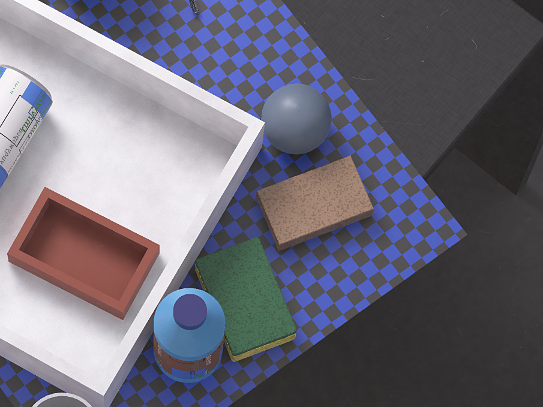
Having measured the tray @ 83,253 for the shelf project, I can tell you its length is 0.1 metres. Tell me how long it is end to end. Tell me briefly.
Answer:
The answer is 0.1 metres.
